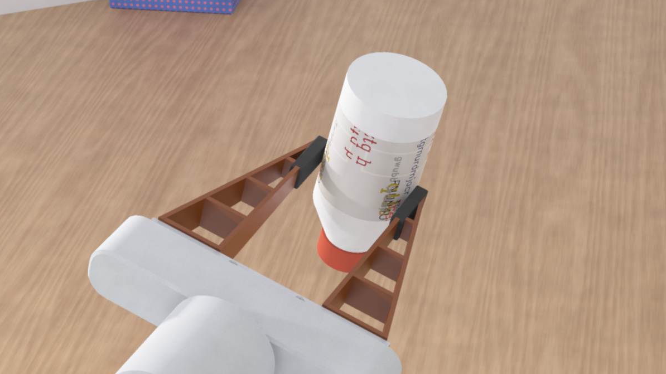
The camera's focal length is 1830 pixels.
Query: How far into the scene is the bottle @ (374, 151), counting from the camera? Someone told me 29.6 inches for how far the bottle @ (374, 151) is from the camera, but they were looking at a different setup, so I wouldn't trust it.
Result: 33.3 inches
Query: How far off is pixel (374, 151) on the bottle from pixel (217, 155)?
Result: 79.8 inches
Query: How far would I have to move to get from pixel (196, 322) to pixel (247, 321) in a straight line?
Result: 0.9 inches
